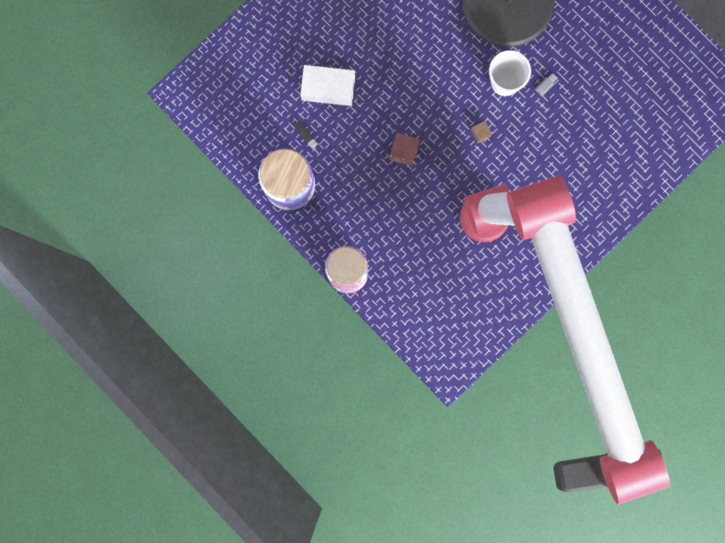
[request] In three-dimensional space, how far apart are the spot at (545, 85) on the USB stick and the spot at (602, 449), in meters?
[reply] 1.01
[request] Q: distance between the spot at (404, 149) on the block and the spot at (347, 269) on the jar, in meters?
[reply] 0.26
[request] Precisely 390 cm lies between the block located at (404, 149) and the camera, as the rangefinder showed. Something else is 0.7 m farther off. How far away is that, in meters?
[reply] 4.6
